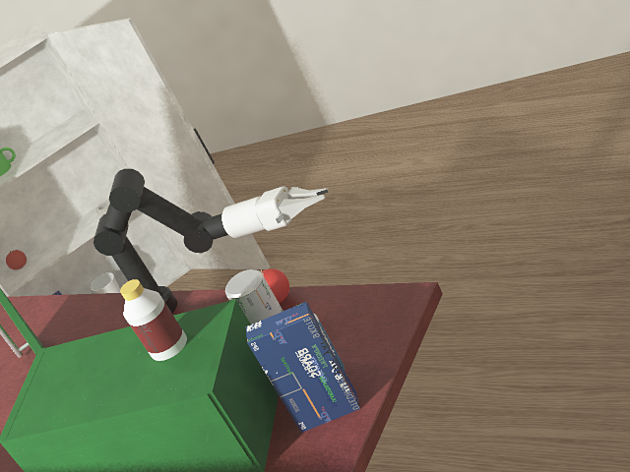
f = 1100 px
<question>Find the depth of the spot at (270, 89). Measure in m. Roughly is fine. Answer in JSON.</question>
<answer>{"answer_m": 4.2}</answer>
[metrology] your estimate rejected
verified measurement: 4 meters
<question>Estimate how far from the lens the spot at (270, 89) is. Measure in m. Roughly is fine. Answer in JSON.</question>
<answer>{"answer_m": 4}</answer>
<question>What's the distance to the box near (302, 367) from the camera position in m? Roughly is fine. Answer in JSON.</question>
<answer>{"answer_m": 1.5}</answer>
